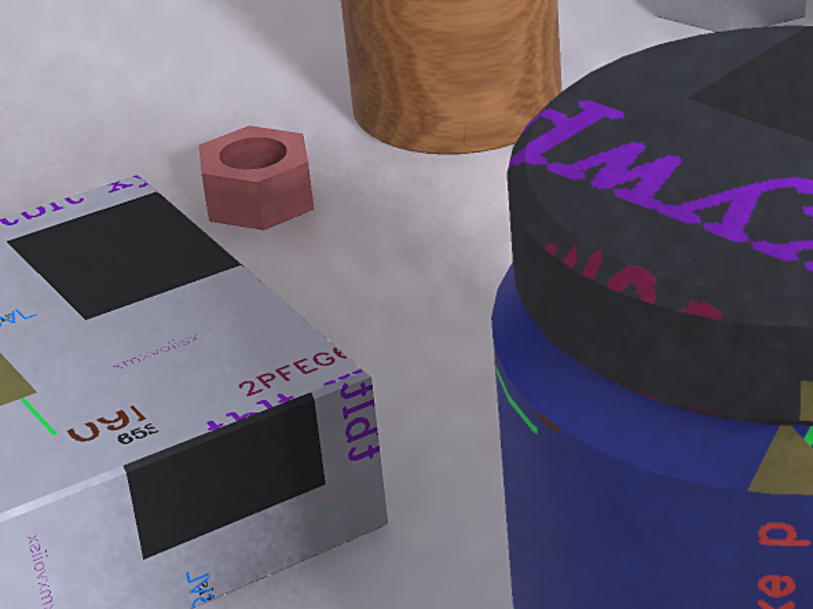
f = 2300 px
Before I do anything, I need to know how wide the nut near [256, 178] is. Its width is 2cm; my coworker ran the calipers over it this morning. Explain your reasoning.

Actual size = 2.0 cm (your figure)
So the width is 2.0 cm.
